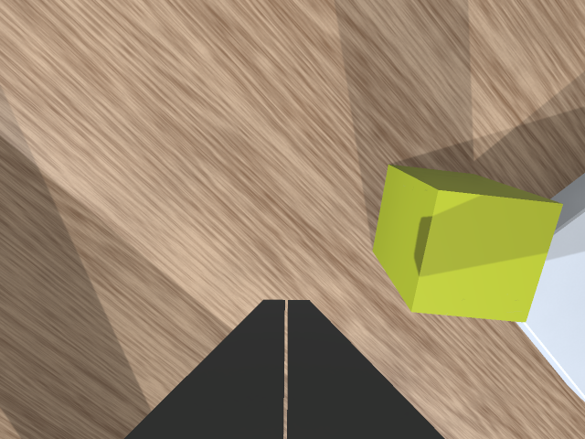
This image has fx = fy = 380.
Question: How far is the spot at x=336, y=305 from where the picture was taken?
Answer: 18.8 centimetres

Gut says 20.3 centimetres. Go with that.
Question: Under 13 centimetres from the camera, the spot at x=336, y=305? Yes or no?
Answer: no

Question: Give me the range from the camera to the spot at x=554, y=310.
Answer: 16.8 centimetres

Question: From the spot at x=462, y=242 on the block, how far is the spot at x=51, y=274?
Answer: 17.8 centimetres

